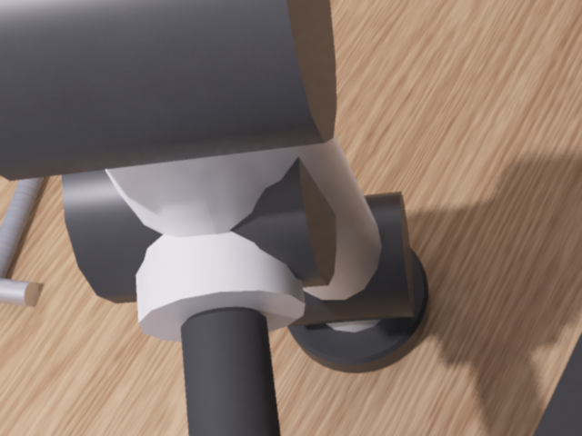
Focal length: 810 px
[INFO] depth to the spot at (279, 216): 37.2 cm
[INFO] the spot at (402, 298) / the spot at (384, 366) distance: 12.2 cm
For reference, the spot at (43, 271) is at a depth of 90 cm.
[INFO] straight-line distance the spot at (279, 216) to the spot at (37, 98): 14.7 cm
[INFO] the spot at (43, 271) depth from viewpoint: 90 cm
